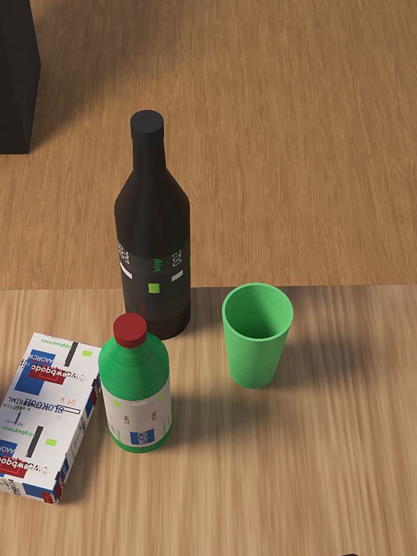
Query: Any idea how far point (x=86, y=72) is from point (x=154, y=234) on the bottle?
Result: 154cm
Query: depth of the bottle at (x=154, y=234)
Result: 85cm
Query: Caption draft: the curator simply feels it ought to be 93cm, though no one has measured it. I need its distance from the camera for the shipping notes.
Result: 85cm
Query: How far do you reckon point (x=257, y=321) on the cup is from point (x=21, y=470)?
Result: 29cm
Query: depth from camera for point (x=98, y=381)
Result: 94cm
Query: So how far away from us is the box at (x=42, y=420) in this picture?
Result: 89cm
